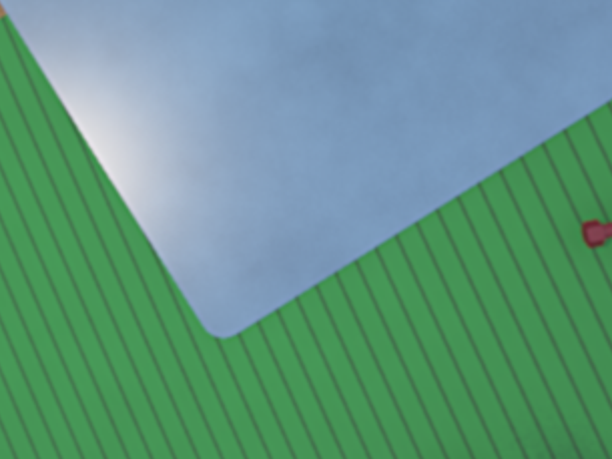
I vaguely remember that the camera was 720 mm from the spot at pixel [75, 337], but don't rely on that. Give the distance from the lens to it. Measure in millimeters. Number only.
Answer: 339
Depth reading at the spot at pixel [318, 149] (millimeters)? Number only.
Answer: 334
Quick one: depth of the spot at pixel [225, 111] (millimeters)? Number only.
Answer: 336
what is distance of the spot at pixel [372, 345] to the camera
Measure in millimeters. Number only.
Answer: 334
